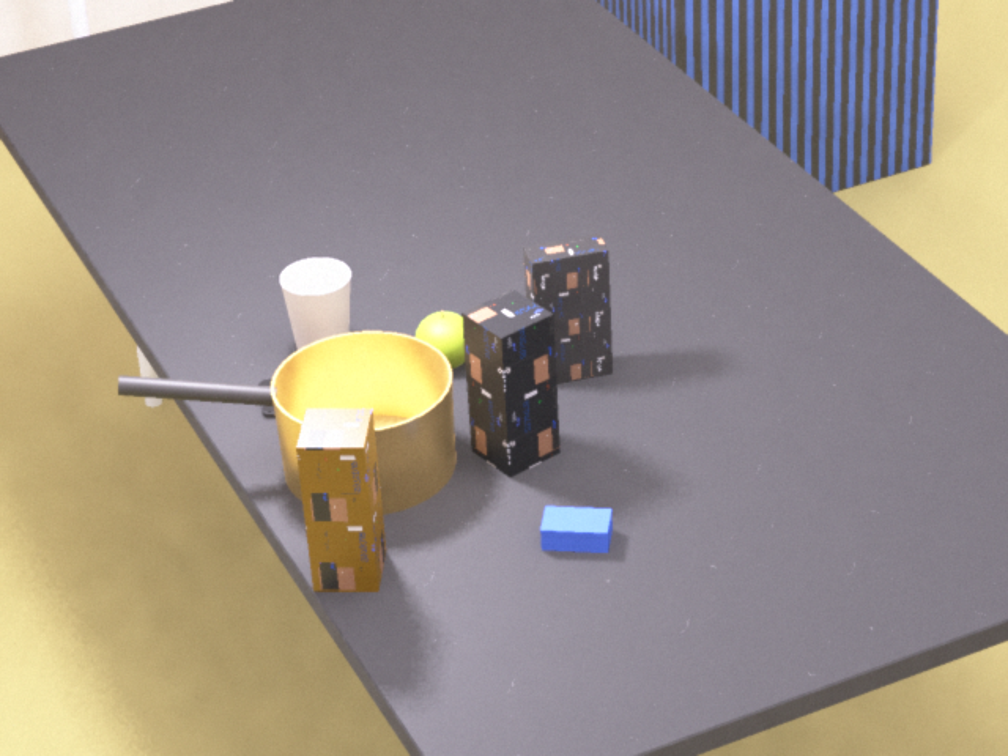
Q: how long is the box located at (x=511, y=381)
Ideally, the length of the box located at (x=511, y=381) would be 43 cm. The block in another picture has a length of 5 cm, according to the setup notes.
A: 20 cm
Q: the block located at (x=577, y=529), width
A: 5 cm
